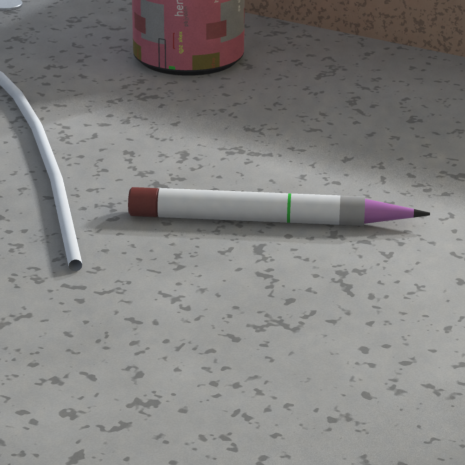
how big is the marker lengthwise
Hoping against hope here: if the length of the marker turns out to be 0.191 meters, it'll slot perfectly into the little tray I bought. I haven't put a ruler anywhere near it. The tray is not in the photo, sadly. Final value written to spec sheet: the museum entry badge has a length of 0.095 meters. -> It's 0.141 meters long.
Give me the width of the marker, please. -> It measures about 0.014 meters.
